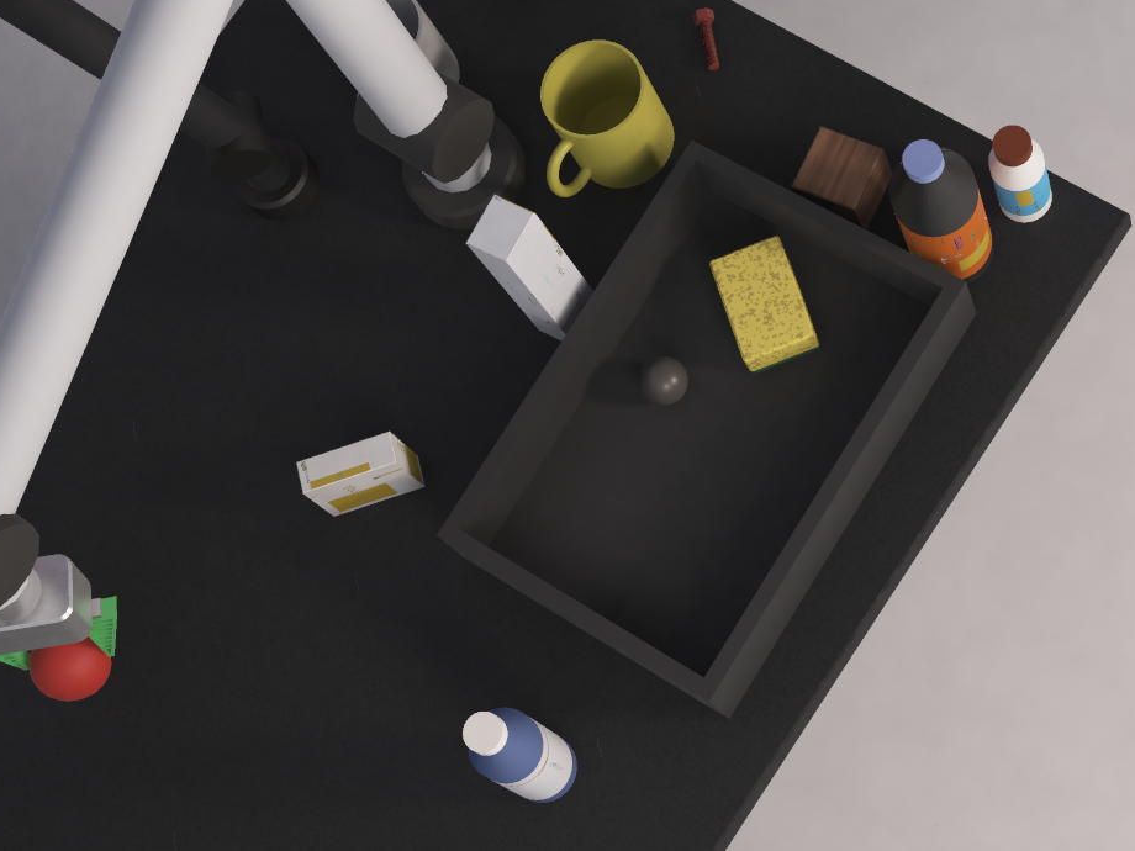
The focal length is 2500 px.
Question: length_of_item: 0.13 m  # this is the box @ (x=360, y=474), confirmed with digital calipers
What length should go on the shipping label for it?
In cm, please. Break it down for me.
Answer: True size = 13.0 cm (given)
No estimate is needed, so the answer is 13.0 cm.
